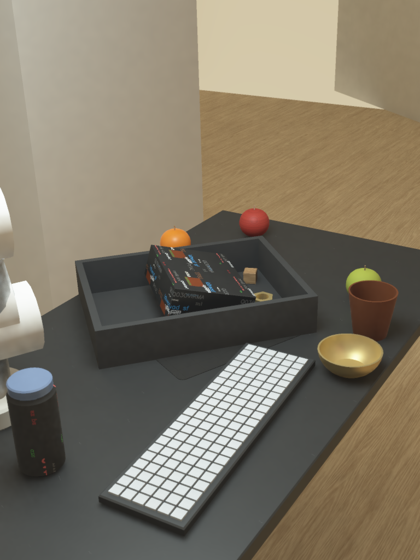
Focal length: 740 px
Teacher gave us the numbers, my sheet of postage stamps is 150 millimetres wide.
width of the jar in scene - 62 millimetres
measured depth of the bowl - 1263 millimetres
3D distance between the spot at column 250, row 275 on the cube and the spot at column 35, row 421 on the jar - 665 millimetres
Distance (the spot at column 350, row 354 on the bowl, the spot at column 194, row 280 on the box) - 308 millimetres
